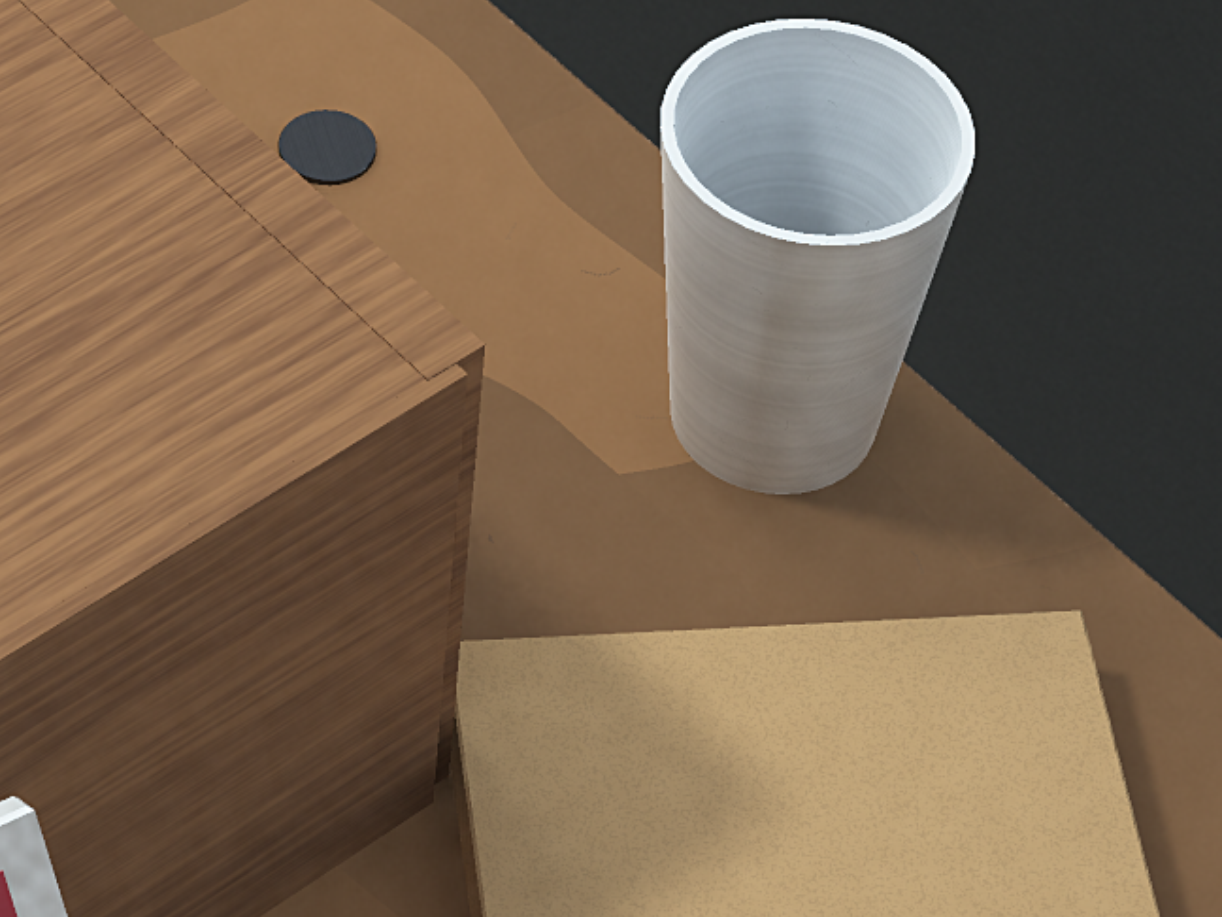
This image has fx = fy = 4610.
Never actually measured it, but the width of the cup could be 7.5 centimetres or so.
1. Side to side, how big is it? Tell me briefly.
Something like 6.3 centimetres.
